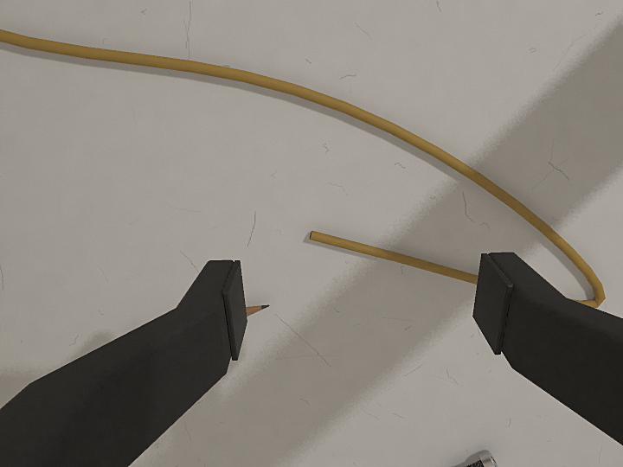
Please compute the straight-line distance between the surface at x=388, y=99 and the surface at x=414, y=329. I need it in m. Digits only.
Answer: 0.15
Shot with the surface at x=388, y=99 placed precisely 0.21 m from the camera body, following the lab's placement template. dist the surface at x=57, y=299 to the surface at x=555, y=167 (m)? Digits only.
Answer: 0.3
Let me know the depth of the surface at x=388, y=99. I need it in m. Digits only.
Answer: 0.21
